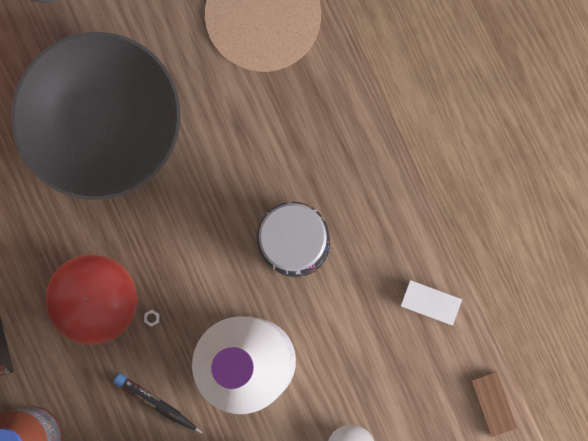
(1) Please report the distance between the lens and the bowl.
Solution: 5.6 feet
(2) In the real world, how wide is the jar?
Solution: 0.2 feet
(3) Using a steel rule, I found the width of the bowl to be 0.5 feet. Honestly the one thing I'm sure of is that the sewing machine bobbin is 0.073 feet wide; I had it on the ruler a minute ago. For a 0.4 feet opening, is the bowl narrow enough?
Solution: no
